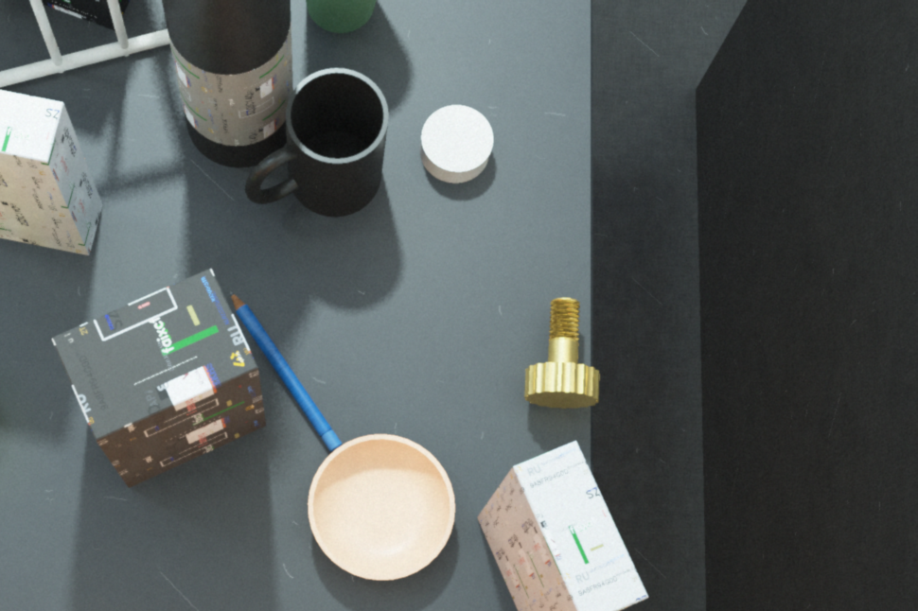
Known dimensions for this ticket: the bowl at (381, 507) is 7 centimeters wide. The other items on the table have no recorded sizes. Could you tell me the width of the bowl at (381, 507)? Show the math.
Physical size ≈ 7.0 cm (given)
Answer: 7.0 cm
